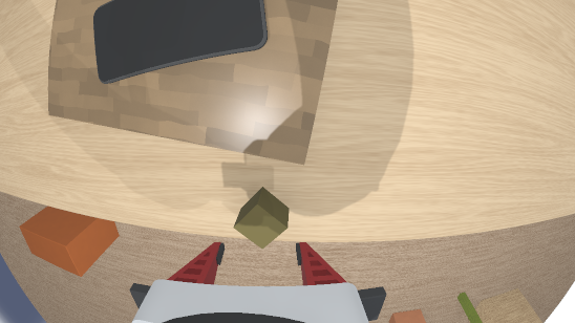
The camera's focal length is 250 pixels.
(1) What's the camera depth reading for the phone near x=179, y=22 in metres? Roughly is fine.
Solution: 0.14 meters.
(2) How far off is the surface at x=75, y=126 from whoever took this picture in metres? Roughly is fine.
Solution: 0.18 meters.
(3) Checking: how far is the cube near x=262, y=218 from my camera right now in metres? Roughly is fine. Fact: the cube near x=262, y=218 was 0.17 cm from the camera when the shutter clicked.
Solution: That 0.17 cm doesn't fit this picture. I'd estimate 0.17 meters.
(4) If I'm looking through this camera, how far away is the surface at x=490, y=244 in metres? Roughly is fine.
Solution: 1.28 meters.
